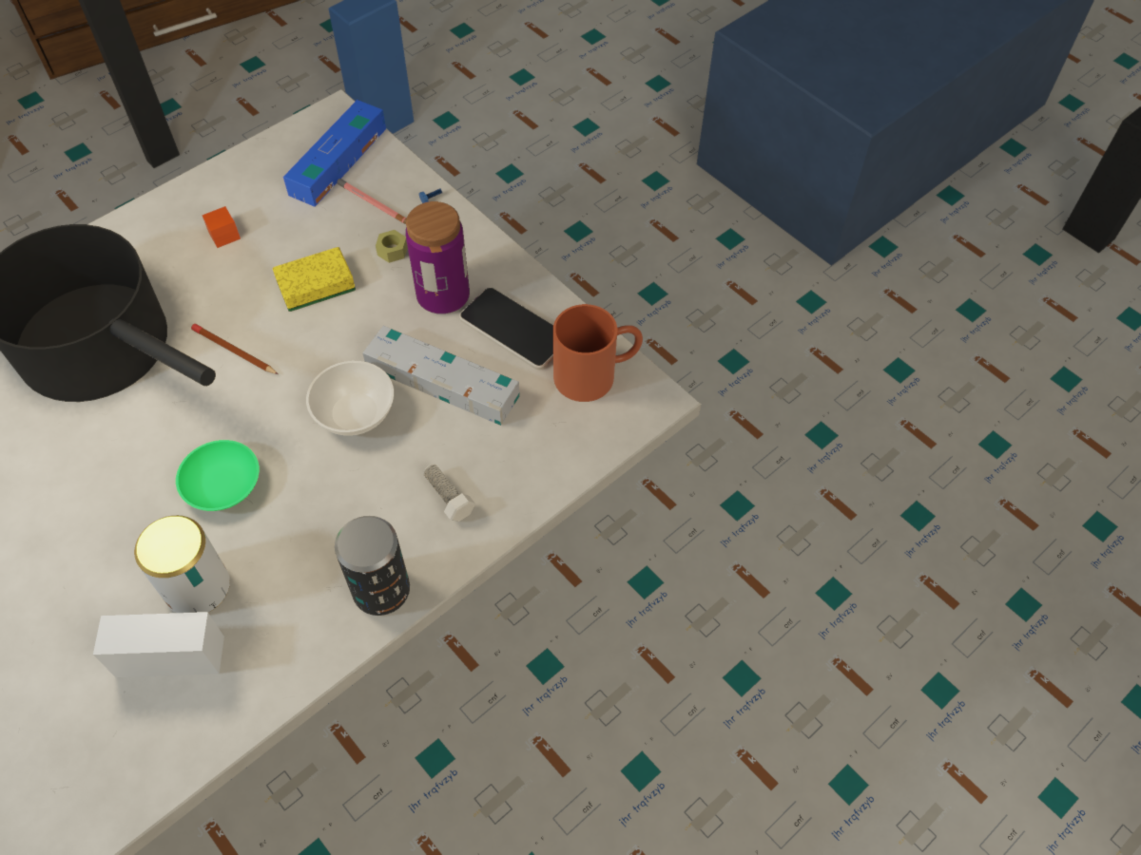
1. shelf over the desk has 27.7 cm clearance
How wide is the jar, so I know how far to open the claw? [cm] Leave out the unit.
7.1
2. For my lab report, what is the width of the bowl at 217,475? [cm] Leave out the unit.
9.5
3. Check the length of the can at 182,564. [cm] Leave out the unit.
12
